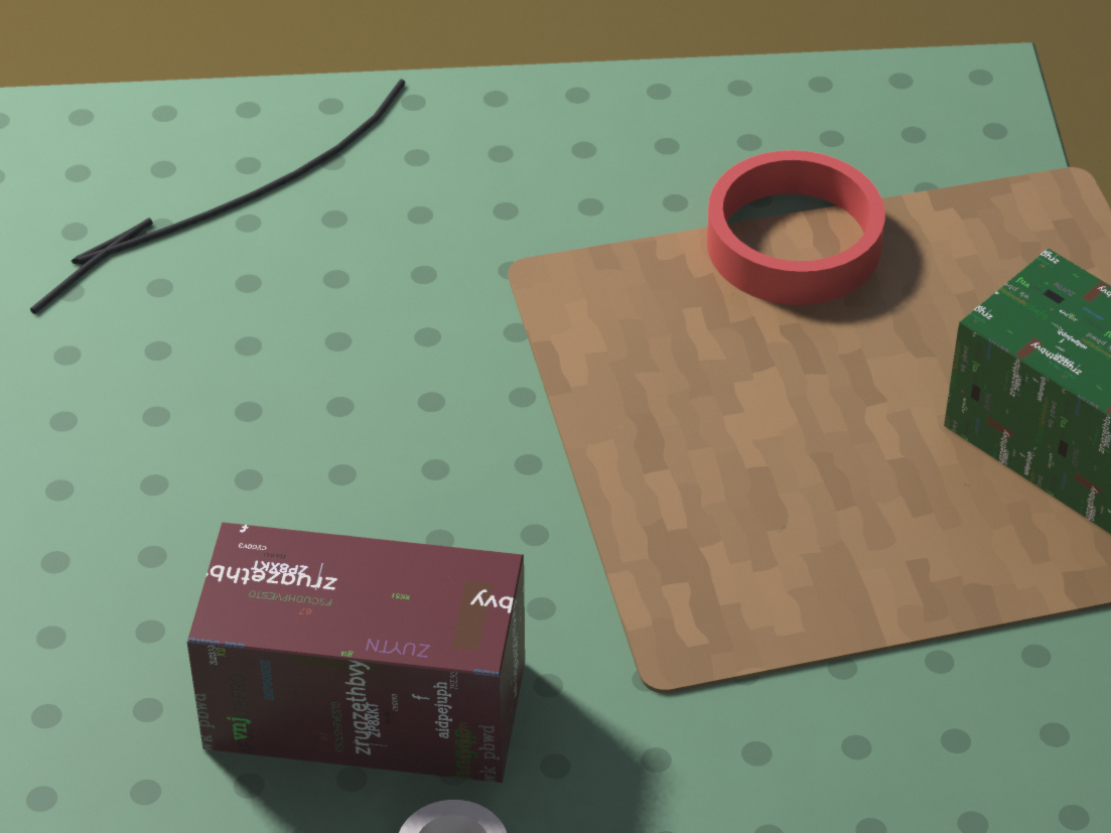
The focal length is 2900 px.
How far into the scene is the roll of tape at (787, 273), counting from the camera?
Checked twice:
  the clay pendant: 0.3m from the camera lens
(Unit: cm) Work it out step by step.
Physical size: about 9.0 cm
Edge pixels: (707, 221), (883, 234)
Size in the image = sqrt((883 - 707)^2 + (234 - 221)^2) = 176 px
Distance = focal length * physical size / size in the image = 2900 * 9.0 / 176 = 148.3 cm
